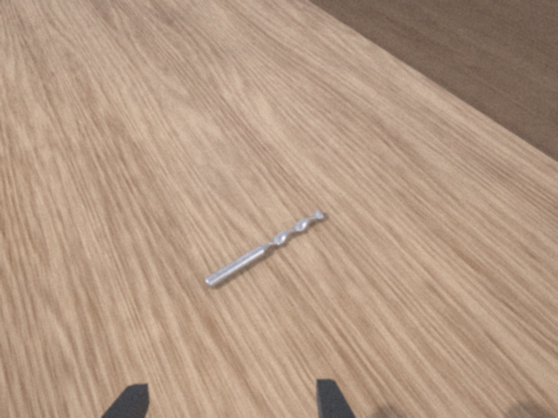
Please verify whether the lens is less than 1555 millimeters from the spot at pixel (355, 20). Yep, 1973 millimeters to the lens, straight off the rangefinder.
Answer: No.
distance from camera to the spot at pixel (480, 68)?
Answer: The camera is 1693 millimeters from the spot at pixel (480, 68).
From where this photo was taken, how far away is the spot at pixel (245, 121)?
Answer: It's 250 millimeters away.
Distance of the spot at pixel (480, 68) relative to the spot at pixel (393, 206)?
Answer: 1703 millimeters
